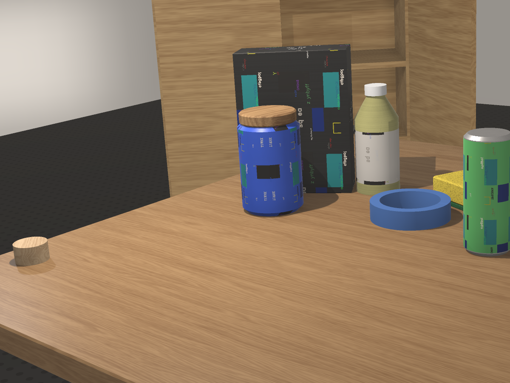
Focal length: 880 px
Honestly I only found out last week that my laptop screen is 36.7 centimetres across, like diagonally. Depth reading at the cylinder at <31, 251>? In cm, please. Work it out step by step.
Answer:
True size ≈ 4.0 cm
Opposite edges: (14, 253), (48, 248)
Size in the image = sqrt((48 - 14)^2 + (253 - 248)^2) = 34 px
Distance = focal length * true size / size in the image = 880 * 4.0 / 34 = 103.5 cm
